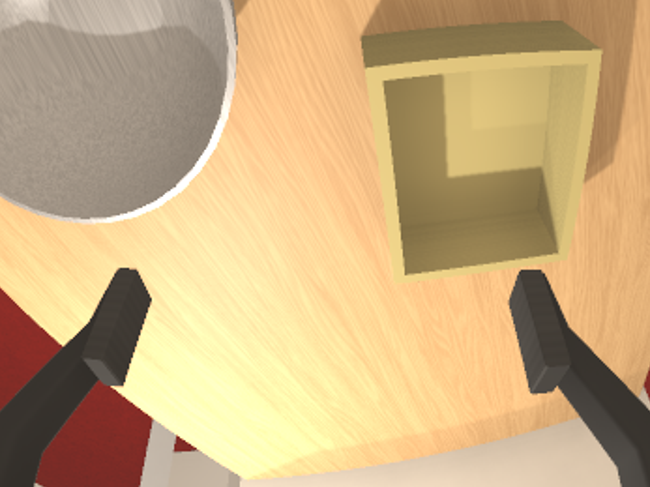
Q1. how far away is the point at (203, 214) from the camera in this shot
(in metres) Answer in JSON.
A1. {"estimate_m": 0.284}

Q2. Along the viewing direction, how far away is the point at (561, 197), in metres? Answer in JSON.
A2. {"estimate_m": 0.227}

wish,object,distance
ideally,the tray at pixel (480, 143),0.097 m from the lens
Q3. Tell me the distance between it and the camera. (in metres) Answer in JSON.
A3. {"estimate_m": 0.242}

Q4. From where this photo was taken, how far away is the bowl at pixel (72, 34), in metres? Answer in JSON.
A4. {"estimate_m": 0.2}

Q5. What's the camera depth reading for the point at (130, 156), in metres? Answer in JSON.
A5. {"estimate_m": 0.219}

